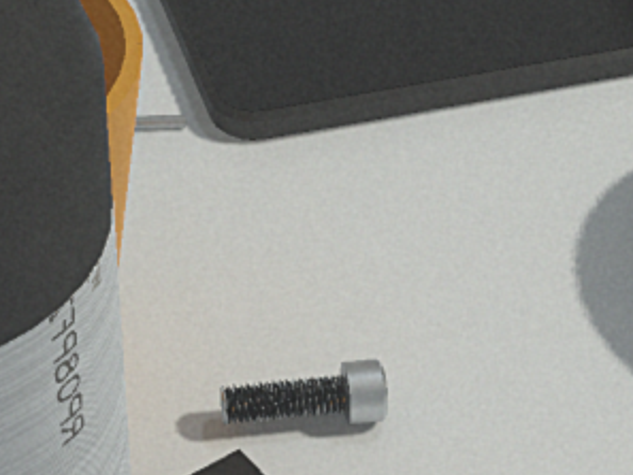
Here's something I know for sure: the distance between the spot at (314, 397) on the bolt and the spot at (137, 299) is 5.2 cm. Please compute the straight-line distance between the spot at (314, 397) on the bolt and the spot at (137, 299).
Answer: 5.2 cm
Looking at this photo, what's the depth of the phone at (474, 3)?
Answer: Around 48.2 cm
